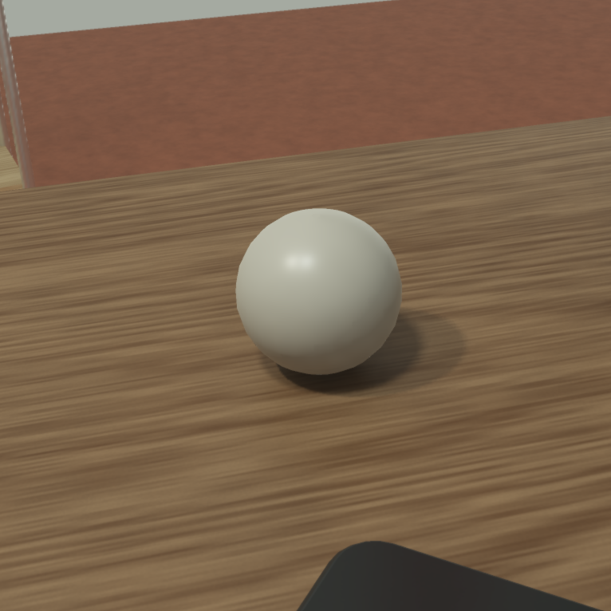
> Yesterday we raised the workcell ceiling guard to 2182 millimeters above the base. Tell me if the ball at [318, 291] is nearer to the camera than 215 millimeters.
No
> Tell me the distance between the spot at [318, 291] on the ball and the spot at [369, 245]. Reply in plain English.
Measured in 3D, the distance from the spot at [318, 291] on the ball to the spot at [369, 245] is 21 millimeters.
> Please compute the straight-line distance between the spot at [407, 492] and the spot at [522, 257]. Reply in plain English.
Going straight from the spot at [407, 492] to the spot at [522, 257] covers 133 millimeters.
